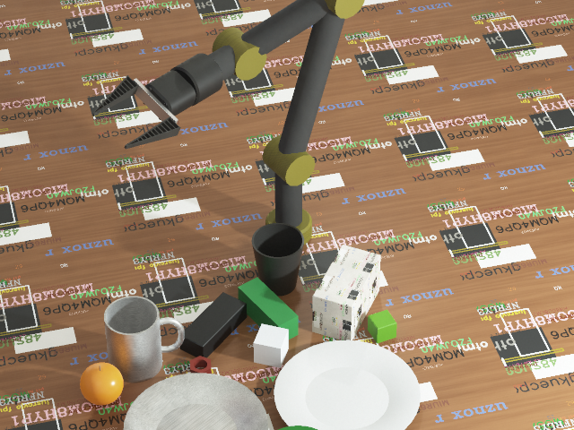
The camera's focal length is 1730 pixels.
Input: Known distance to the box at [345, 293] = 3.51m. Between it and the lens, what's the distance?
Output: 3.51m.
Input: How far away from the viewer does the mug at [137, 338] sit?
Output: 3.39m.
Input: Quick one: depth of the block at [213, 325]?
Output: 3.53m.
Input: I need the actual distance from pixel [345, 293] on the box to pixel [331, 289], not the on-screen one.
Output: 0.03m.
